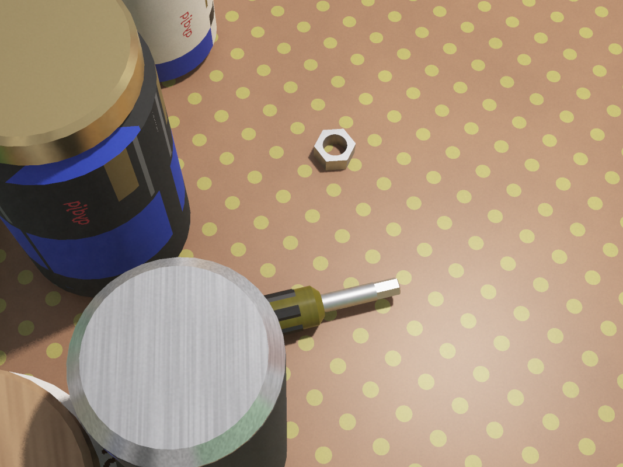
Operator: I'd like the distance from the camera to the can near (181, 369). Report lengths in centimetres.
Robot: approx. 19.4 cm
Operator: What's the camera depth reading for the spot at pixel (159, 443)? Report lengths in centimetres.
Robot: approx. 18.7 cm
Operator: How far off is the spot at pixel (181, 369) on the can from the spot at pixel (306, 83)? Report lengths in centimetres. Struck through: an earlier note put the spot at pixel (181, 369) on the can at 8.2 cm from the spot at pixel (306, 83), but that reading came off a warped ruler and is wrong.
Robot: approx. 22.2 cm
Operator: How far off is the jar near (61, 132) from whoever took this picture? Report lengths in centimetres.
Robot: approx. 23.1 cm
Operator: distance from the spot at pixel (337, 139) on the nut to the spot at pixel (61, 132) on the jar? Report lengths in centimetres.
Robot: approx. 16.3 cm
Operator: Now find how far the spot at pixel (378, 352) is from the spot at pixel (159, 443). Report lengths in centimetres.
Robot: approx. 16.1 cm
